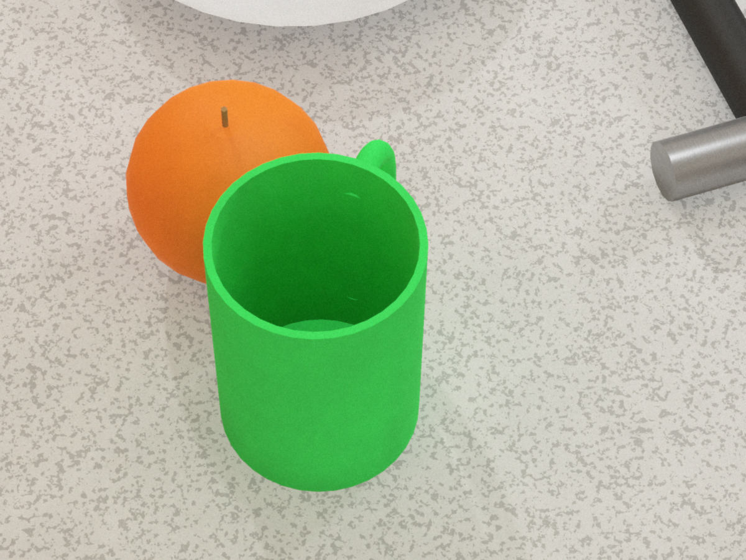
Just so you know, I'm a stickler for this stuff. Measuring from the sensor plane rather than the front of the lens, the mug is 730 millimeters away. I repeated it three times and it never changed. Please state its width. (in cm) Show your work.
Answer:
Distance: about 73.0 cm, as given
Edges: (211, 330), (424, 307)
Size in the image = sqrt((424 - 211)^2 + (330 - 307)^2) = 214 px
Focal length: about 2030 px
True size = distance * size in the image / focal length = 73.0 * 214 / 2030 = 7.7 cm
